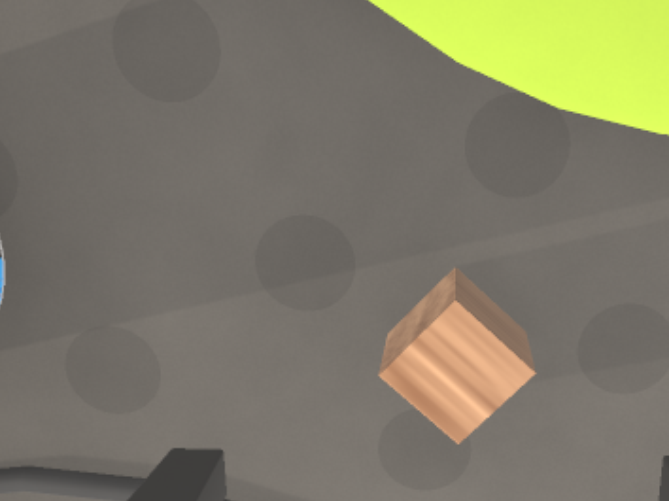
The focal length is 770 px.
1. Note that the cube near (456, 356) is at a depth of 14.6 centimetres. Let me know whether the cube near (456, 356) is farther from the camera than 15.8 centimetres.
no
